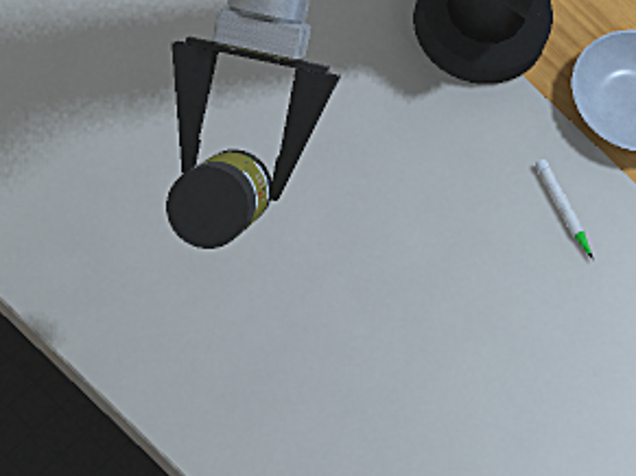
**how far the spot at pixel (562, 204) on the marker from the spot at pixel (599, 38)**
0.17 m

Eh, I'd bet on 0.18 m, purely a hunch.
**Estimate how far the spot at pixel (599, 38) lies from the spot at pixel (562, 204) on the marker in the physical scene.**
0.17 m

